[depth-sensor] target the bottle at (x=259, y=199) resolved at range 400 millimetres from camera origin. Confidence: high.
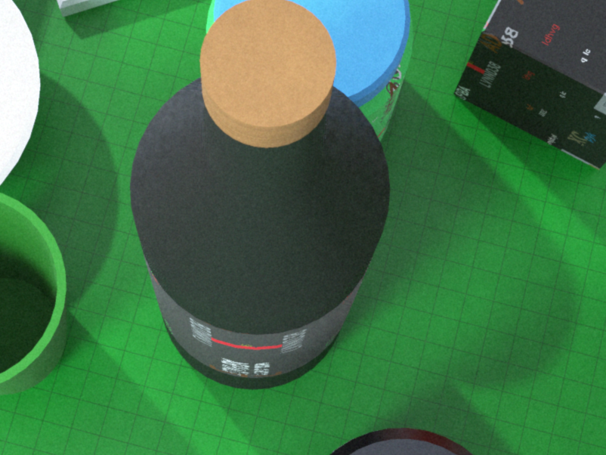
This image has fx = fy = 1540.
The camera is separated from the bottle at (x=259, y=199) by 400 millimetres.
